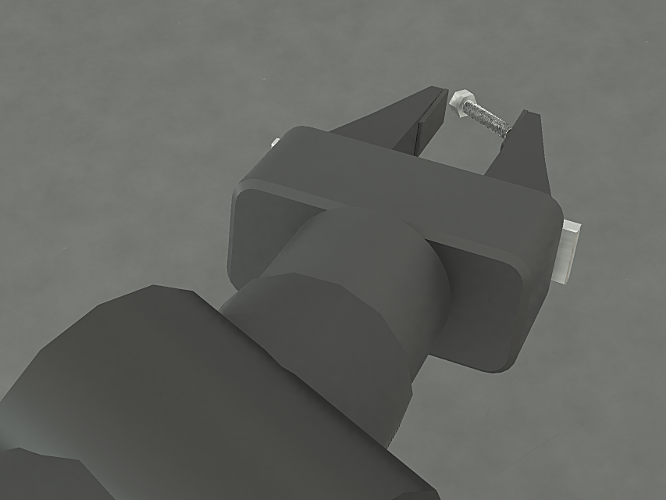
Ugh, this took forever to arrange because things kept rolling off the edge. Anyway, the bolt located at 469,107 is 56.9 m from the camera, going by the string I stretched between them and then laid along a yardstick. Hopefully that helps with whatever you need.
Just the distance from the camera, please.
About 56.9 cm, going by the photo. Is 56.9 m a typo?

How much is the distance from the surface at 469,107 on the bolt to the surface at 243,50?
155.3 cm

